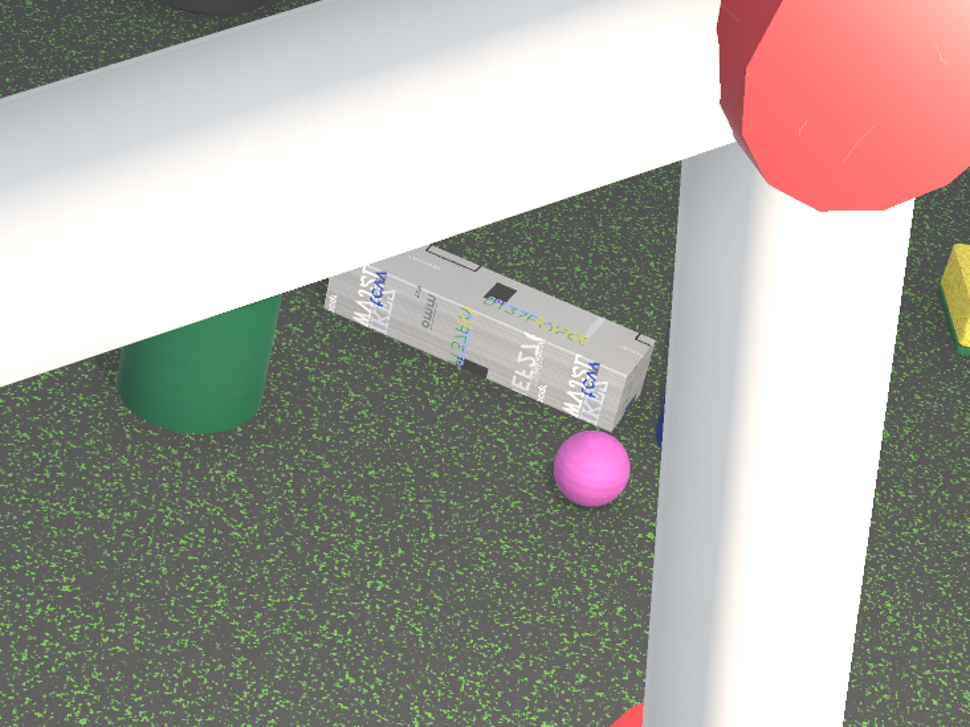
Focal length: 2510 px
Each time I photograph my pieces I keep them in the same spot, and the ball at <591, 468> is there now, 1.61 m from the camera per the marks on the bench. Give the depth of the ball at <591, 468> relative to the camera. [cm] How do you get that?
Distance from the camera = 161.0 cm, as given
Answer: 161.0 cm
